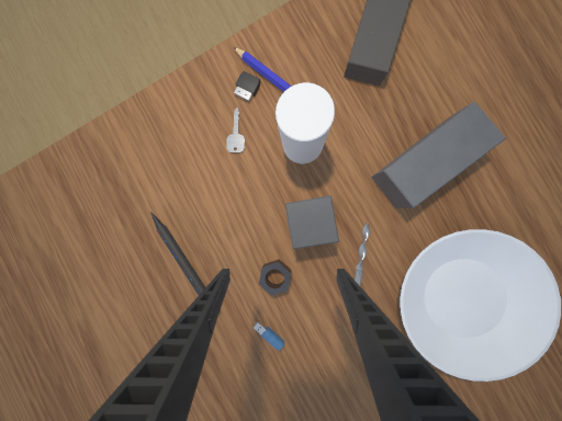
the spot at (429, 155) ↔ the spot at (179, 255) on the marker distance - 27.8 cm.
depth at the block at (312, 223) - 21.9 cm.
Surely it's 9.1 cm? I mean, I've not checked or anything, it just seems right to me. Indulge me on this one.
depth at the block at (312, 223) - 21.9 cm.
